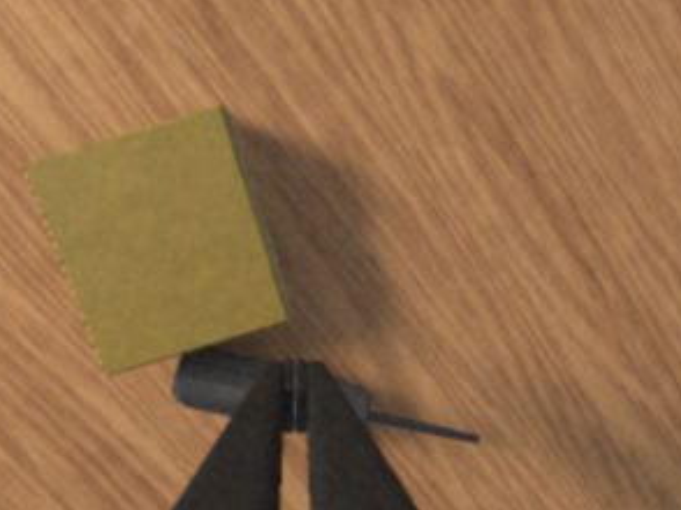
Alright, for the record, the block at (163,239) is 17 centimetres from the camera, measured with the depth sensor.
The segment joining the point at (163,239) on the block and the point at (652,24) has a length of 23 centimetres.
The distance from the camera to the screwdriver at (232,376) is 20 centimetres.
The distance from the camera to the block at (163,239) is 17 centimetres.
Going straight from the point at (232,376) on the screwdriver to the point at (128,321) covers 5 centimetres.
